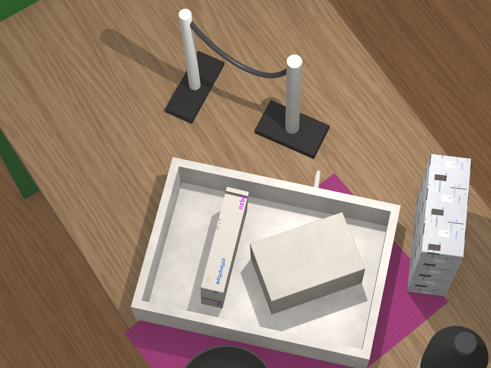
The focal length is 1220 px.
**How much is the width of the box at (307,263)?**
About 0.16 metres

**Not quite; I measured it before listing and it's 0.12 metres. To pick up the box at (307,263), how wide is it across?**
0.12 metres

